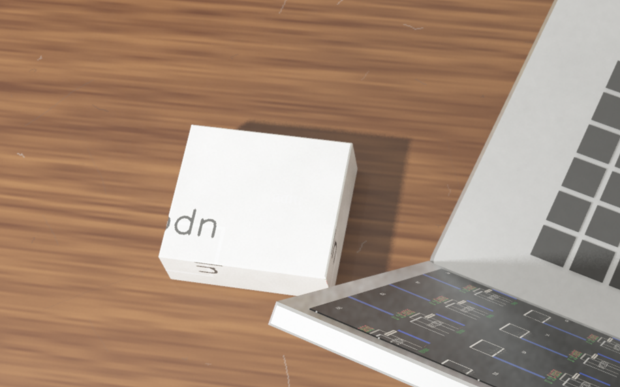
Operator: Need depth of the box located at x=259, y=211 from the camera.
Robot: about 66cm
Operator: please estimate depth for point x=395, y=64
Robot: about 71.8cm
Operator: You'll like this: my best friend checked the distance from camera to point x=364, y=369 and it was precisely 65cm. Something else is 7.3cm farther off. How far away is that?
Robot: 72.3cm
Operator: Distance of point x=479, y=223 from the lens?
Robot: about 66.1cm
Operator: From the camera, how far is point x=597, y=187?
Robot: about 66.1cm
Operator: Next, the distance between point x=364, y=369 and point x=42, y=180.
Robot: about 19cm
